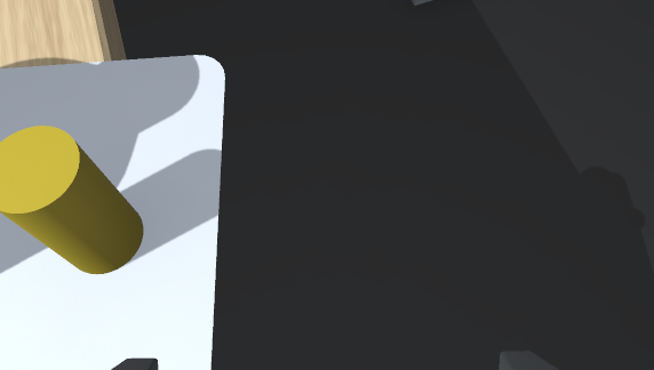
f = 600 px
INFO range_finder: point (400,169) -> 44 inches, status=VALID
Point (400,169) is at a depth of 44 inches.
